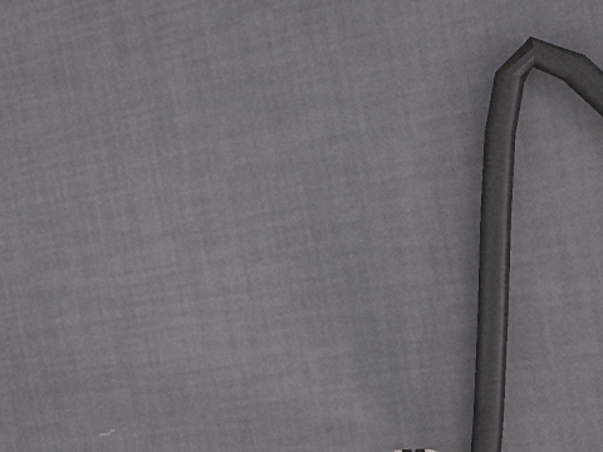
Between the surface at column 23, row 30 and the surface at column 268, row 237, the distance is 8 centimeters.
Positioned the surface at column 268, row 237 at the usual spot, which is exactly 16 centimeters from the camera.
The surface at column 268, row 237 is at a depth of 16 centimeters.
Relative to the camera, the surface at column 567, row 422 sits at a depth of 15 centimeters.
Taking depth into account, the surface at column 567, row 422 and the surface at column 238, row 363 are 8 centimeters apart.
